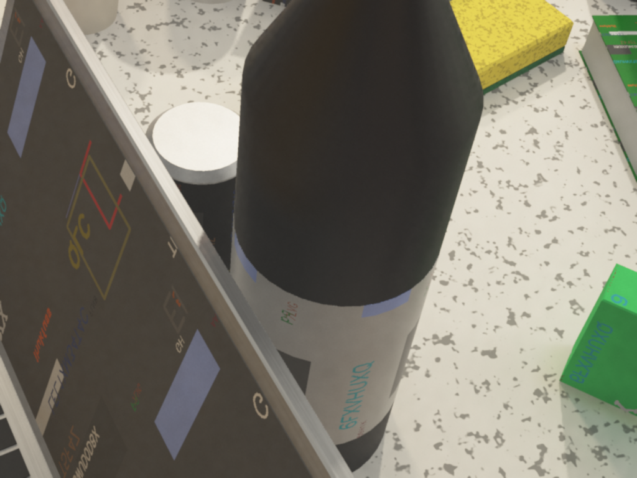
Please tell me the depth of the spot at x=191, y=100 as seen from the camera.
Approximately 696 mm
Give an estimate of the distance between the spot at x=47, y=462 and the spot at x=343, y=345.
Approximately 174 mm
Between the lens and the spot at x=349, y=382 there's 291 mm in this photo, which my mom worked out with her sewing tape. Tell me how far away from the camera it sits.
291 mm
